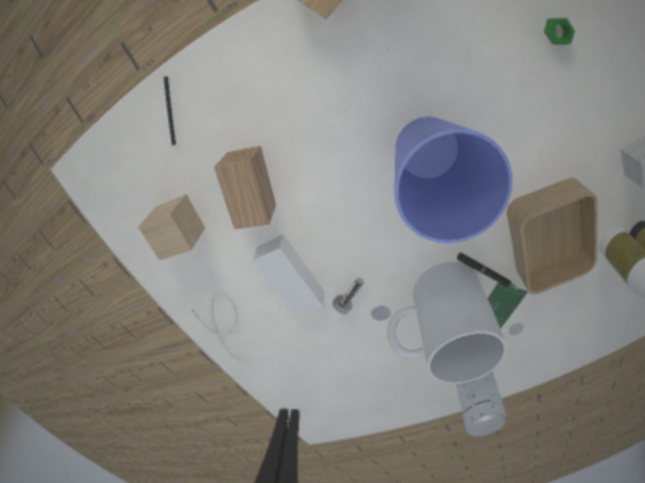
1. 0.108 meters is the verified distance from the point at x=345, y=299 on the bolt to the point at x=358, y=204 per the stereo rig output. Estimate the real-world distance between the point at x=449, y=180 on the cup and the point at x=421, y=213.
0.057 meters
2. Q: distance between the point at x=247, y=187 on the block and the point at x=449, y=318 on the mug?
0.21 meters
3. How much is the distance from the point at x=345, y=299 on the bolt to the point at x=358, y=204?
0.108 meters
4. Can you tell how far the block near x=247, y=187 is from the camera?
0.283 meters
